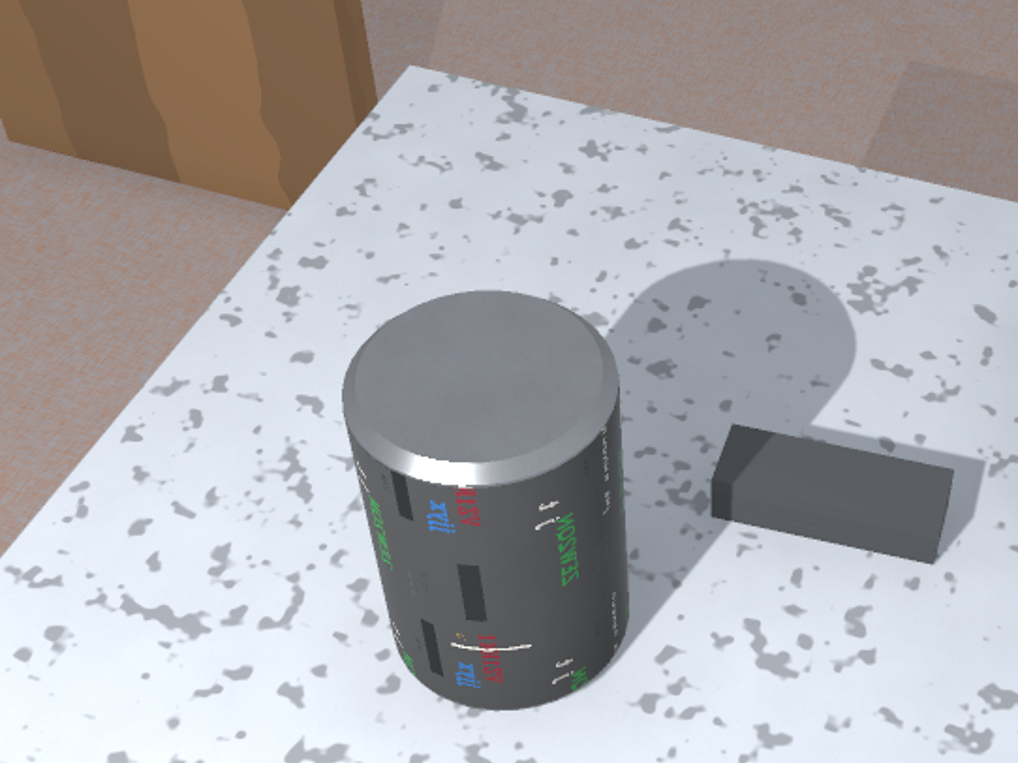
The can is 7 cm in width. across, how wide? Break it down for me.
Physical size ≈ 7.0 cm (as stated)
Answer: 7.0 cm
